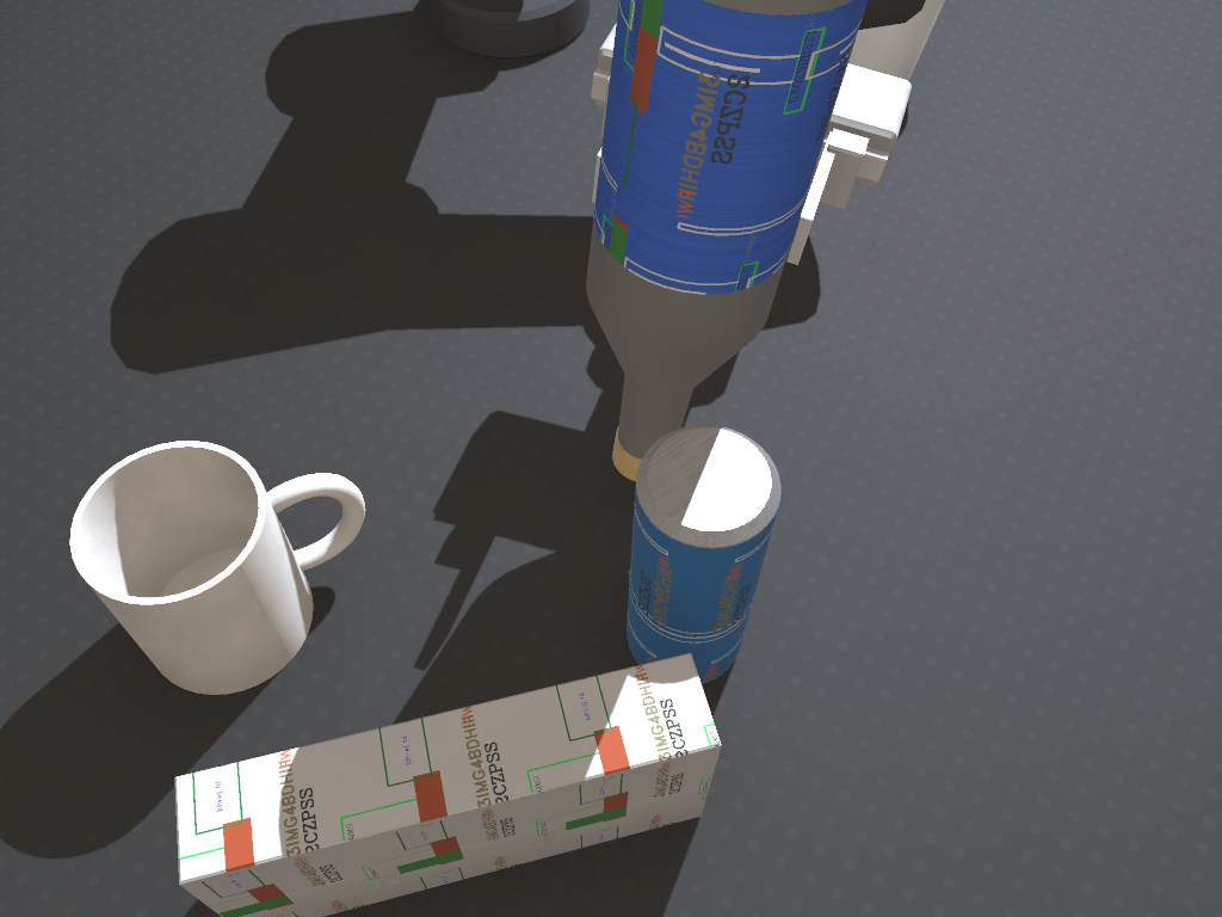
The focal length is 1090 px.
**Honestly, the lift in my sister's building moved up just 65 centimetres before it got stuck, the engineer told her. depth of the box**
It's roughly 37.5 centimetres from the lens.

